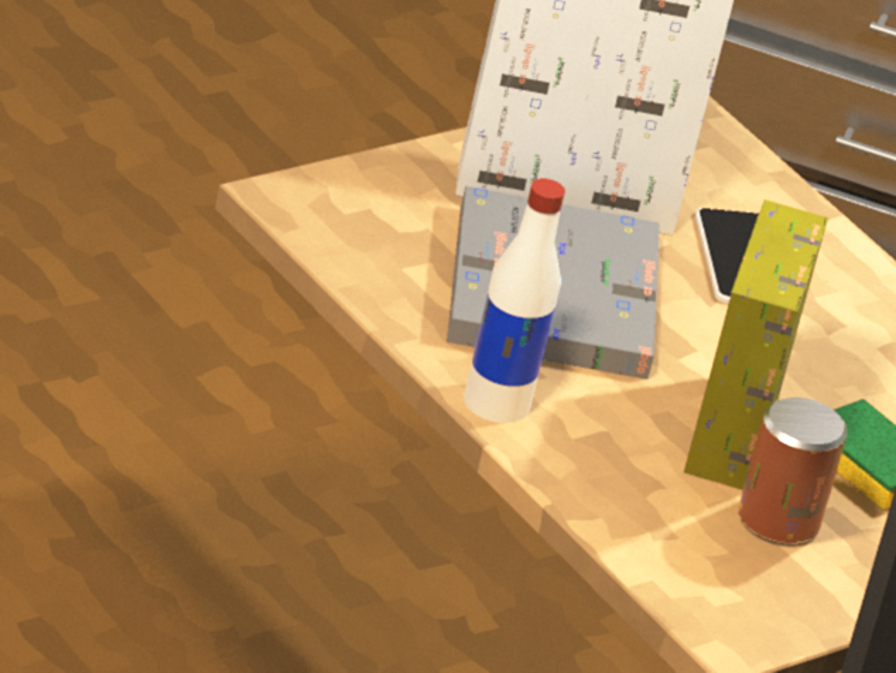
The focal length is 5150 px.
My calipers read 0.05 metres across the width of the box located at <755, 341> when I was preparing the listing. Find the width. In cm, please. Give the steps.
Actual size ~ 5.0 cm (your figure)
So the width is 5.0 cm.
